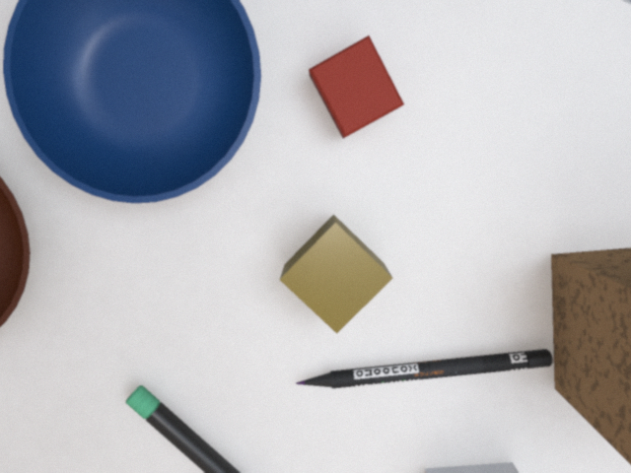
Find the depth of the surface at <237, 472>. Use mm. about 277 mm
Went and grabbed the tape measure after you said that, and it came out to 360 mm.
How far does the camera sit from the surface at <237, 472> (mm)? 360 mm
